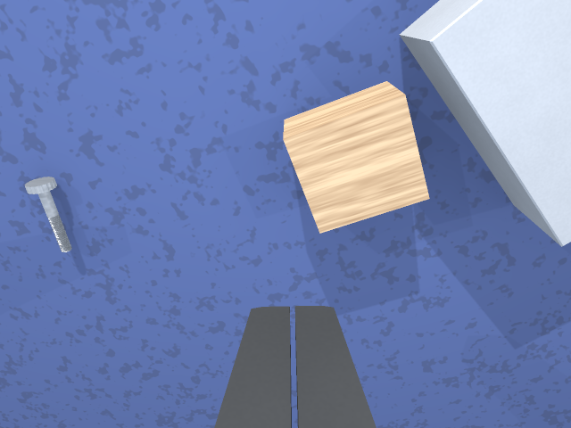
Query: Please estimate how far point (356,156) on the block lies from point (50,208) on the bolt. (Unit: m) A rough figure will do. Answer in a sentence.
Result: The straight-line distance between point (356,156) on the block and point (50,208) on the bolt is 0.11 m.
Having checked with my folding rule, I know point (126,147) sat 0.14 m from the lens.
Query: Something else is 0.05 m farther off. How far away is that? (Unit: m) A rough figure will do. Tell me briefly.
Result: That comes to 0.19 m.
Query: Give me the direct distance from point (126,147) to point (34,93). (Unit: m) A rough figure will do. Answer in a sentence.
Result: A straight line from point (126,147) to point (34,93) would be 0.03 m long.
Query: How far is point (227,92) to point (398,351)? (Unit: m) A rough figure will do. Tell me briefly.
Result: The Euclidean distance from point (227,92) to point (398,351) measures 0.14 m.
